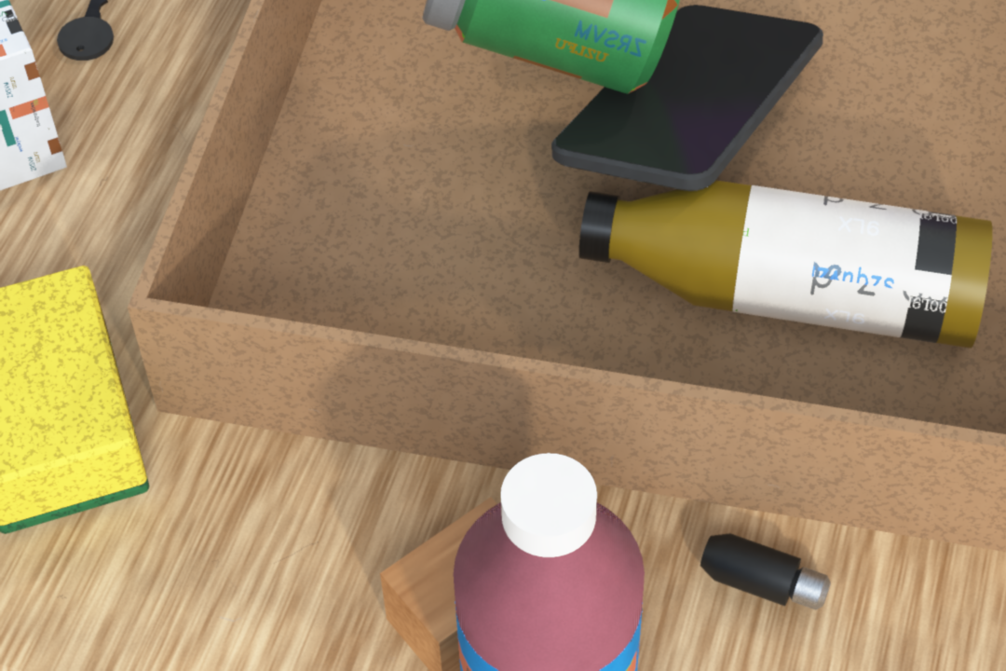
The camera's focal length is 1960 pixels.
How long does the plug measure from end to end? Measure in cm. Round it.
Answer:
5 cm
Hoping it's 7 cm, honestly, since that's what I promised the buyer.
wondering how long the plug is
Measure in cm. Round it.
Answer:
5 cm
